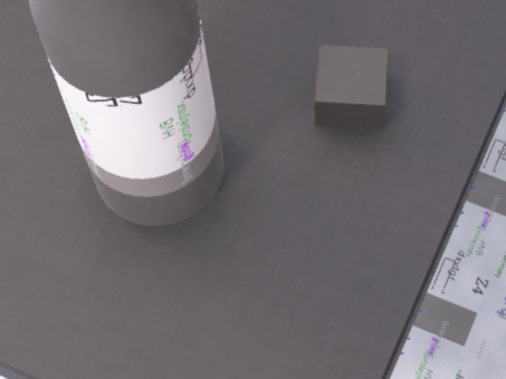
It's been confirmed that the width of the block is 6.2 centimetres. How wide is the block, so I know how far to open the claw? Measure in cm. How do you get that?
True size = 6.2 cm (your figure)
No estimate is needed, so the answer is 6.2 cm.
